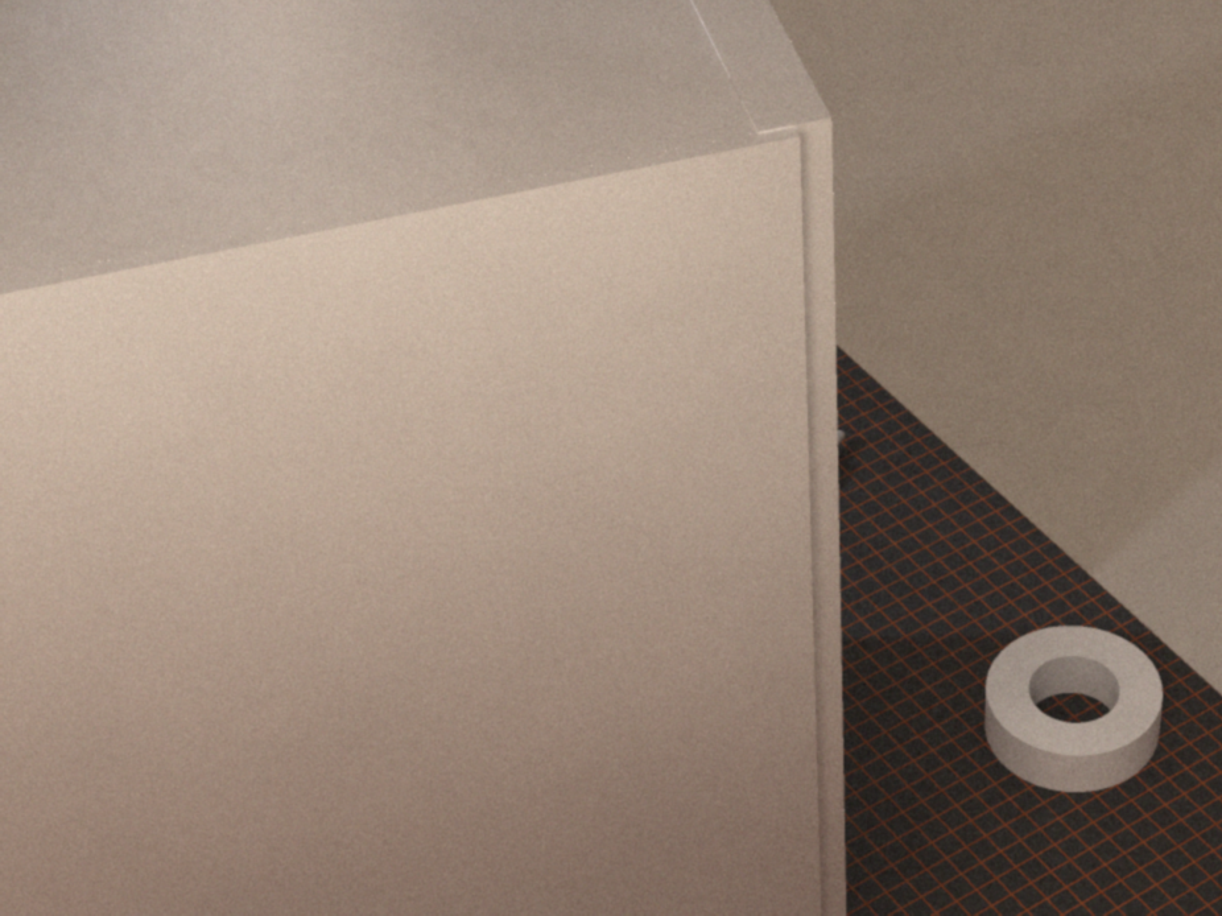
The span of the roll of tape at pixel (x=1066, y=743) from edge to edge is 61 millimeters.
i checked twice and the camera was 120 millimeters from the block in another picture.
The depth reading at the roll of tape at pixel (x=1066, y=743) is 986 millimeters.
